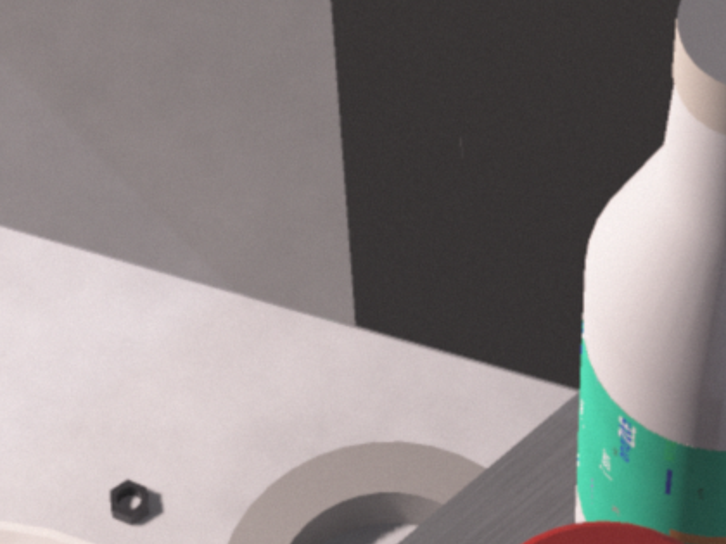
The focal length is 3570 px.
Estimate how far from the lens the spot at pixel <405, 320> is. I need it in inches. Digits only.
80.3

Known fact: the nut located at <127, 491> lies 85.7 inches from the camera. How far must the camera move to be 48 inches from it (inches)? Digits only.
37.7

